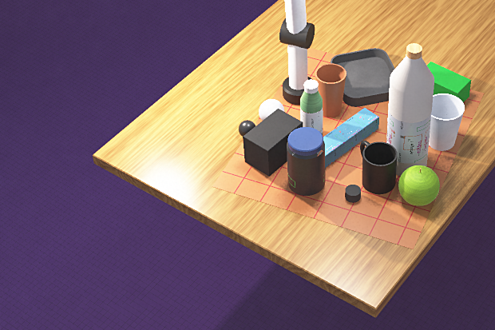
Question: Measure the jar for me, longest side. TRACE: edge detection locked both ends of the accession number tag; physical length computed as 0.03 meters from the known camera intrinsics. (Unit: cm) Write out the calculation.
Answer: Distance from the camera ≈ 207.8 cm
Edges: (305, 127), (305, 195)
Span in pixels = 195 - 127 = 68 px
Focal length ≈ 1020 px
Actual span = distance from the camera × span in pixels / focal length = 207.8 × 68 / 1020 = 13.9 cm
